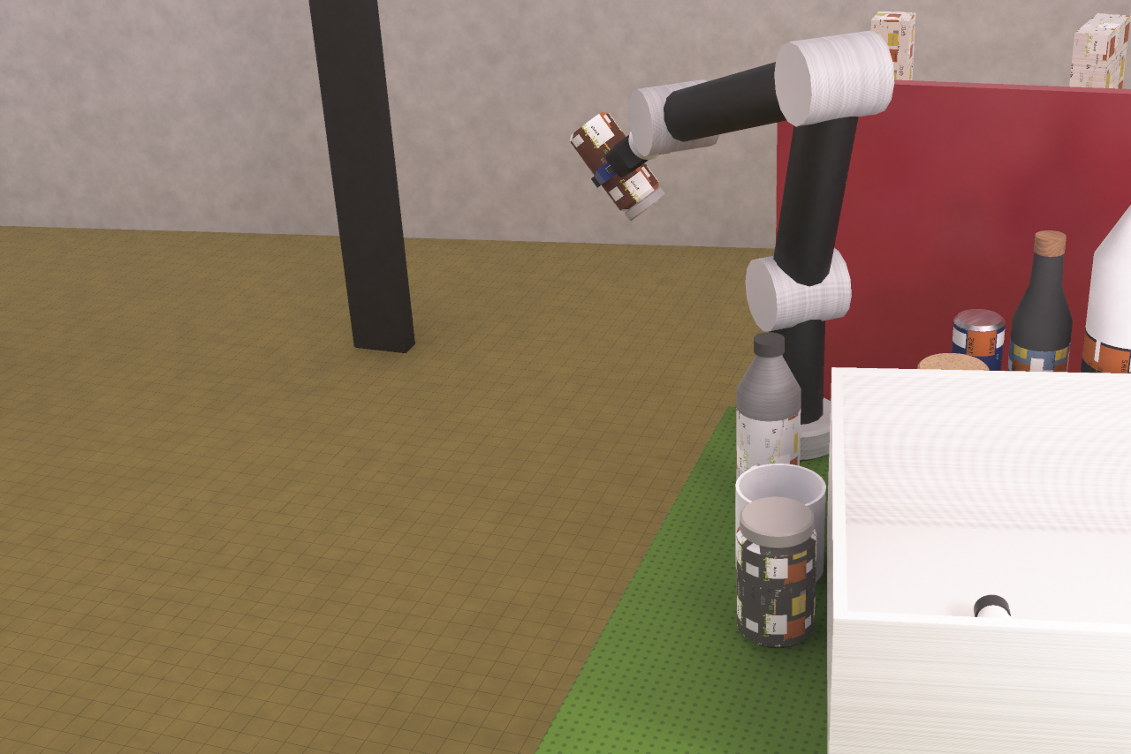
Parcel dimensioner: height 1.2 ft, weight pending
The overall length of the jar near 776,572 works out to 0.4 ft.
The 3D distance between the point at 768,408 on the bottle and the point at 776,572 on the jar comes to 0.7 ft.
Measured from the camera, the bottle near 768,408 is 4.6 ft away.
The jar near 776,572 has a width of 0.2 ft.
